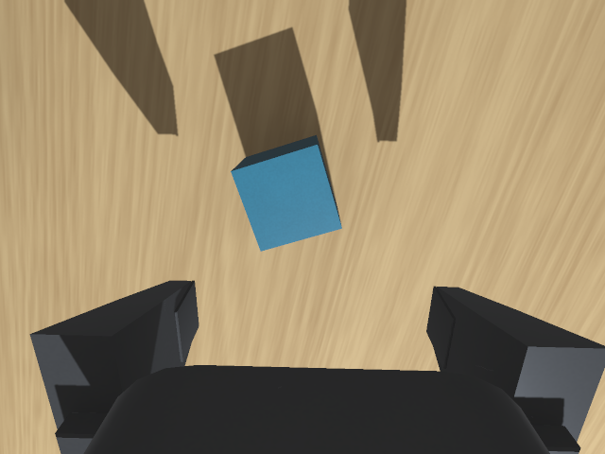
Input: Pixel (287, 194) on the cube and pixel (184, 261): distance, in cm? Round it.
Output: 7 cm.
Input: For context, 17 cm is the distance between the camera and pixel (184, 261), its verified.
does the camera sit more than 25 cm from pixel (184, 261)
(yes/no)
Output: No.
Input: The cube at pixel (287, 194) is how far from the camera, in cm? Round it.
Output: 13 cm.
